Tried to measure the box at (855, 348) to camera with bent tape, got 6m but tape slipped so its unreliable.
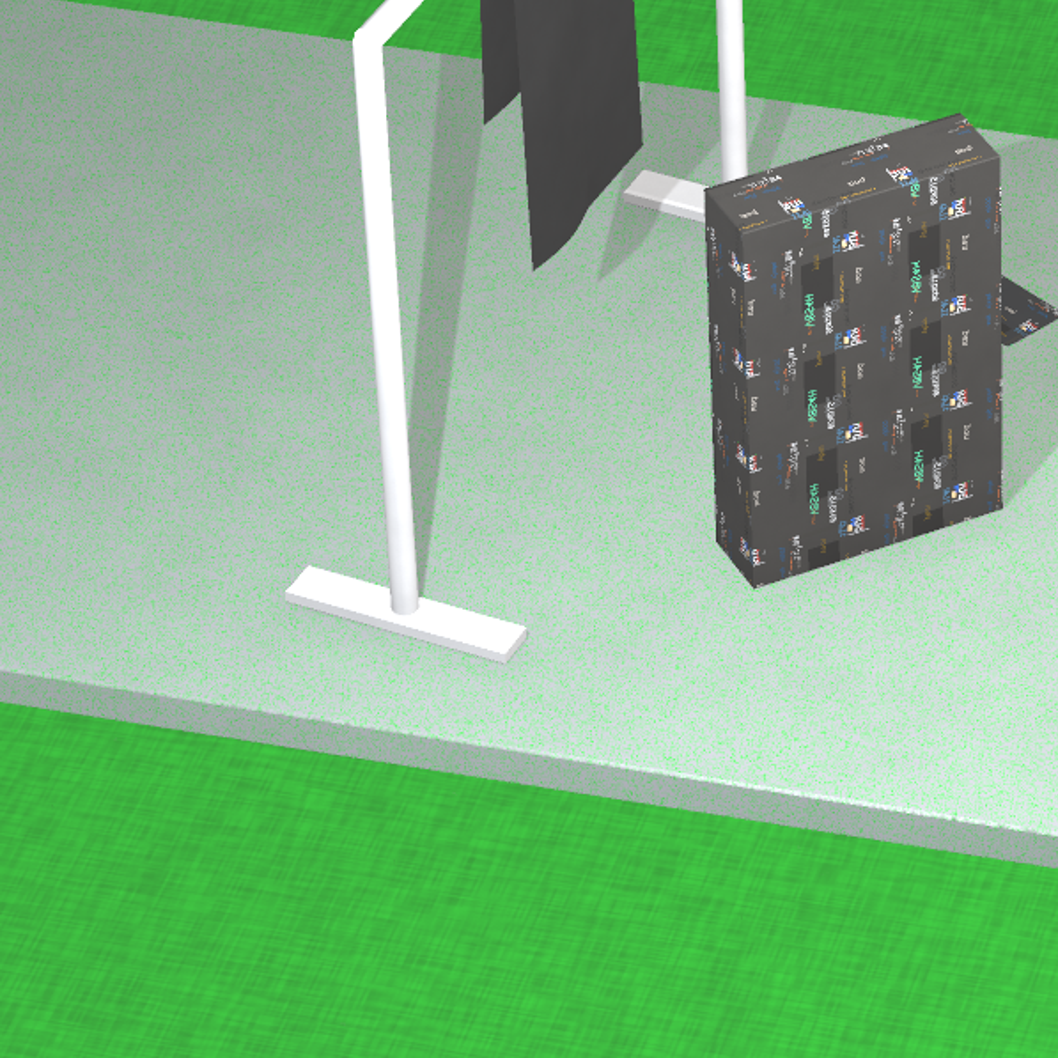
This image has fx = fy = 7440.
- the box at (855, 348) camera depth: 4.77m
